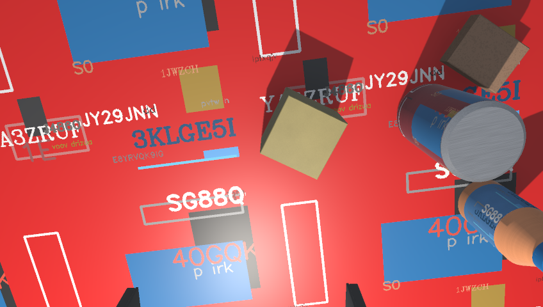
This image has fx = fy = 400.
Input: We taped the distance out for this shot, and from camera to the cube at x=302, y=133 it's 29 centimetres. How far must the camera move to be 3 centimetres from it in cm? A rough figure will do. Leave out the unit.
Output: 26
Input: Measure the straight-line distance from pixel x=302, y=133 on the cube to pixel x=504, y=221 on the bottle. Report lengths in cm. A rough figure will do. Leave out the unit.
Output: 16
